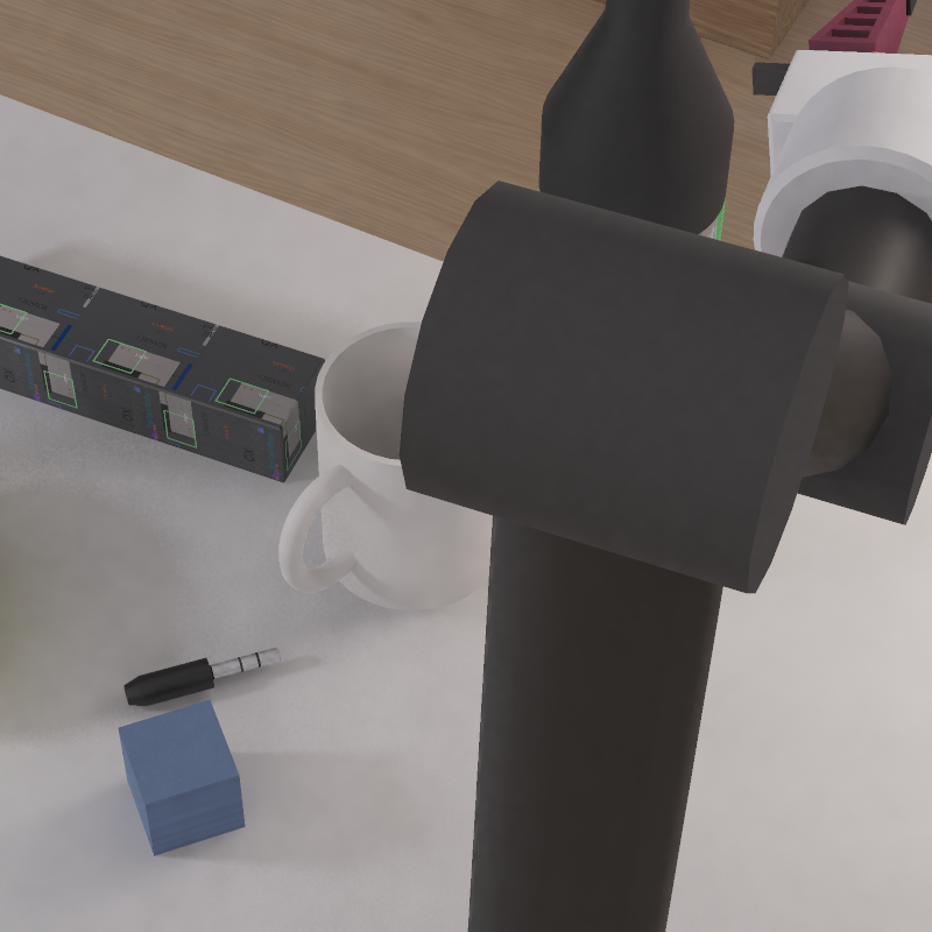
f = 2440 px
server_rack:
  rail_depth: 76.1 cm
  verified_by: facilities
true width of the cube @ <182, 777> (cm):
4.1
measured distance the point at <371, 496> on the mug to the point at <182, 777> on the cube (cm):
13.7
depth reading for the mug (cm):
98.4
